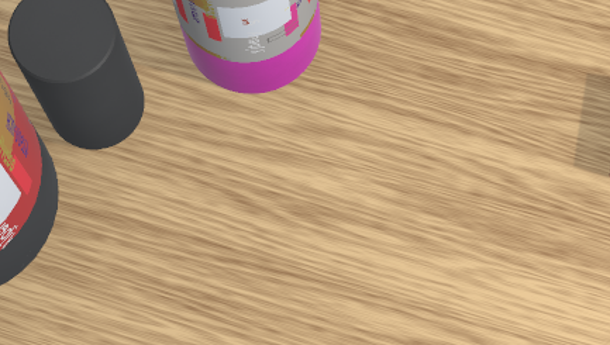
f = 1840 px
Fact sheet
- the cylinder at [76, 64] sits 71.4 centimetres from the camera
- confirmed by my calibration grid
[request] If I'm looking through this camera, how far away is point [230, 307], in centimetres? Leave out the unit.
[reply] 77.4
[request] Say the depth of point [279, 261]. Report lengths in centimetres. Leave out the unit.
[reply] 77.9
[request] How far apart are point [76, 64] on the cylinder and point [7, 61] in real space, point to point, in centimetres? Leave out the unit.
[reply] 10.5
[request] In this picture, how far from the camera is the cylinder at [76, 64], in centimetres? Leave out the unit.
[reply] 71.4
